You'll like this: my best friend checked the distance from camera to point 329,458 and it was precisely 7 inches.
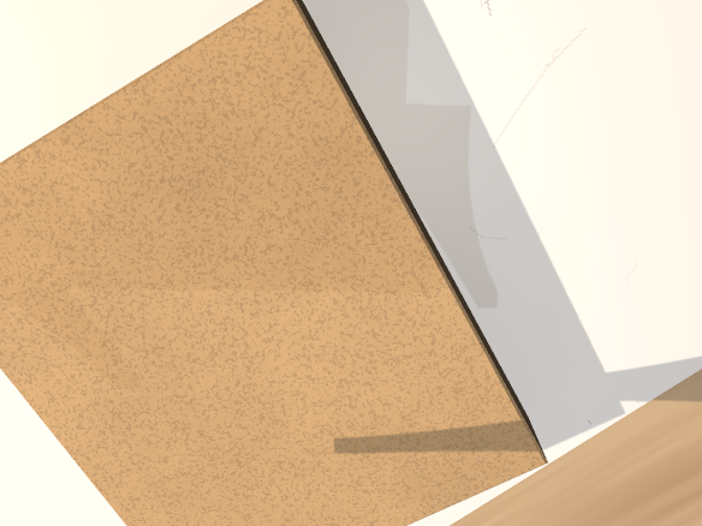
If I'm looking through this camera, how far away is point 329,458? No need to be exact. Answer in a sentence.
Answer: The camera sees point 329,458 at a depth of 7 inches.
